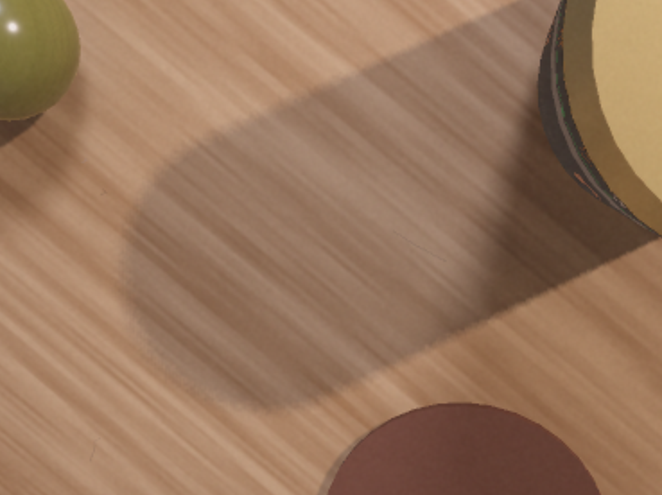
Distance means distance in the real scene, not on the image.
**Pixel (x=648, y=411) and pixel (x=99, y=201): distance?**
It comes to 180 mm.

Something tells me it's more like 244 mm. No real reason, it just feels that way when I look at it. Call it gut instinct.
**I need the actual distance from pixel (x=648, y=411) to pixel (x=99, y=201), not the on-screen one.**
The distance is about 180 mm.

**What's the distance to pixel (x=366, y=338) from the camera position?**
Its depth is about 250 mm.

